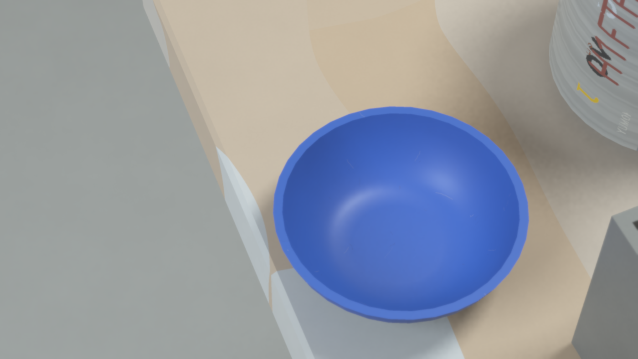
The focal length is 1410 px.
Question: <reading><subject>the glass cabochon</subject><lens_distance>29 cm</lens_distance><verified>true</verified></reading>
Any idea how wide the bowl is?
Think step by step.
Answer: Distance ≈ 45.5 cm
Endpoints: (273, 211), (528, 218)
Size in pixels = √((528 − 273)² + (218 − 211)²) = 255 px
True size = distance × size in pixels ÷ focal length = 45.5 × 255 ÷ 1410 = 8.2 cm
